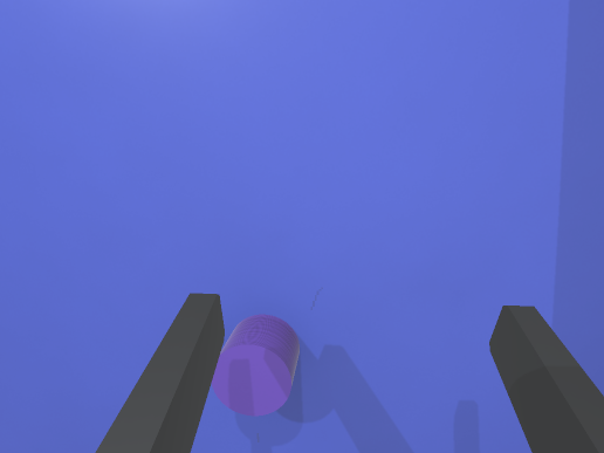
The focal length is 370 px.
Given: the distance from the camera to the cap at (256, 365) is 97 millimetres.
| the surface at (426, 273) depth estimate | 103 millimetres |
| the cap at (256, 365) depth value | 97 millimetres |
